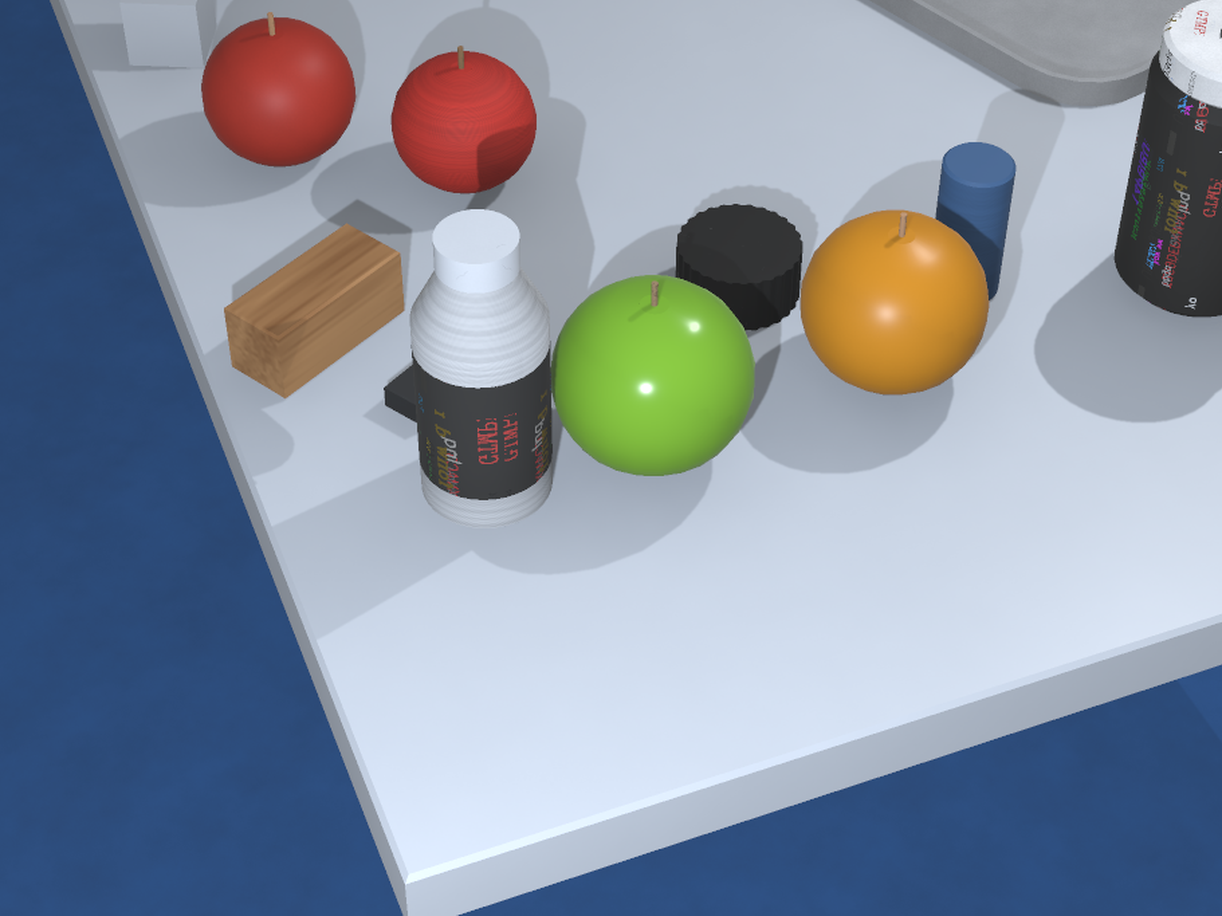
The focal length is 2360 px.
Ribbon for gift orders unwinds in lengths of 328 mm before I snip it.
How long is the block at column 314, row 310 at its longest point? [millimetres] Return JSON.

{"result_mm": 78}

